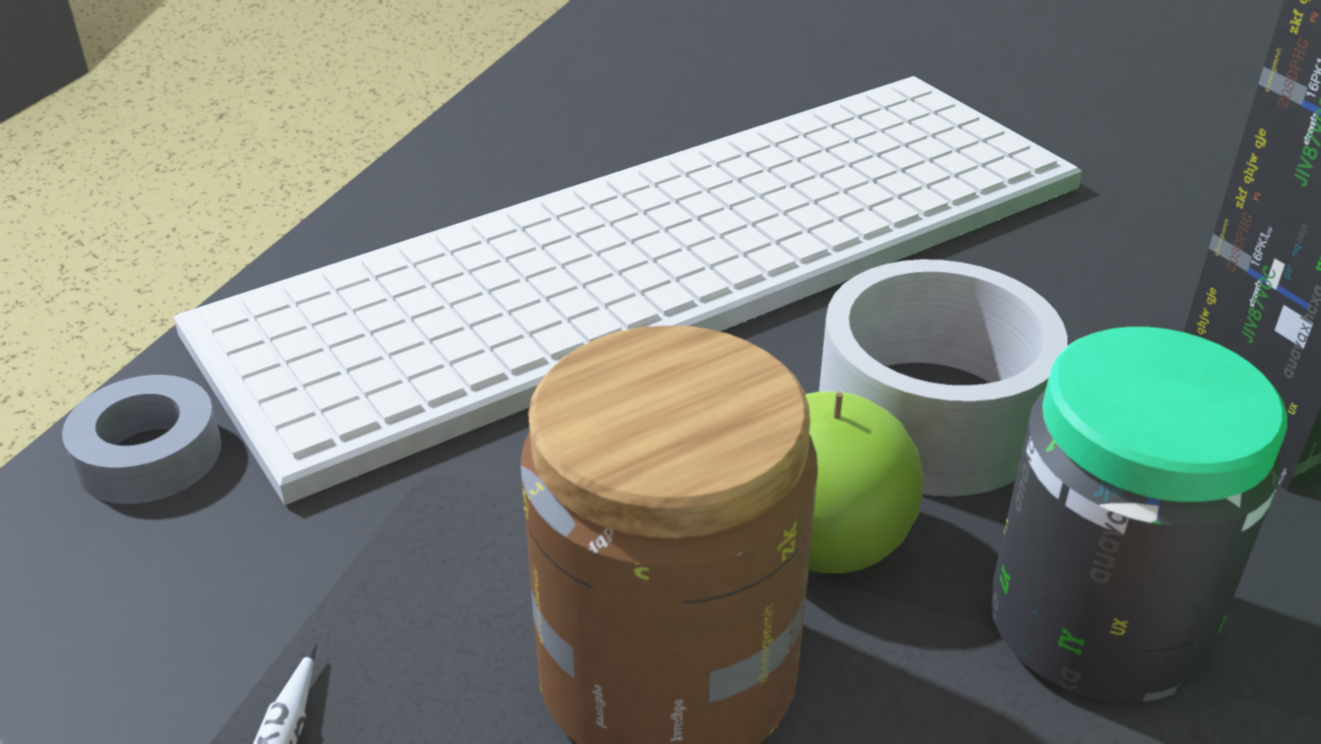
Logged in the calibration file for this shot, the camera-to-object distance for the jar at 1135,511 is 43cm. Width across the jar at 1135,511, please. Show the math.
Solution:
Depth ≈ 43.0 cm (given)
Edge pixels: (1018, 468), (1249, 558)
Apparent size = √((1249 − 1018)² + (558 − 468)²) = 248 px
Focal length ≈ 1340 px
Actual size = depth × apparent size / focal length = 43.0 × 248 / 1340 = 8.0 cm
